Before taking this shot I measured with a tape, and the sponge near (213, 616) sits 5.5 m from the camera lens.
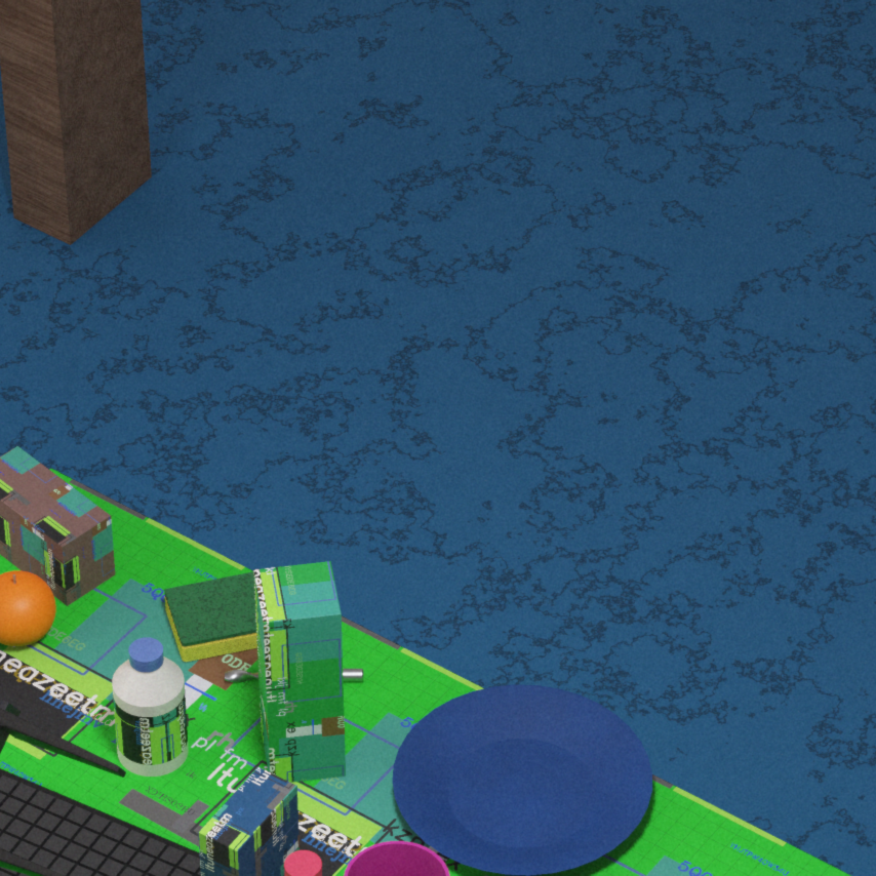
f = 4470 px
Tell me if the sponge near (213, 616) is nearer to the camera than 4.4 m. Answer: no
